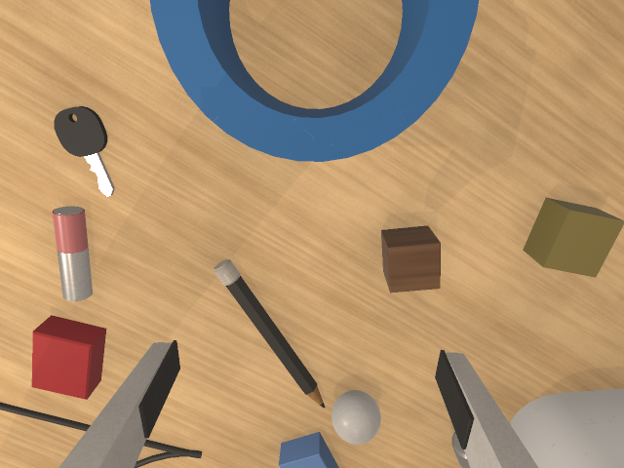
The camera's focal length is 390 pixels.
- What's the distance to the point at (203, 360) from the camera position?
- 24.1 centimetres
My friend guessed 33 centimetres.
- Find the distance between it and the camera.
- 24.1 centimetres
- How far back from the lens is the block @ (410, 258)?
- 18.6 centimetres
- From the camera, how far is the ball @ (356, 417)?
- 22.2 centimetres
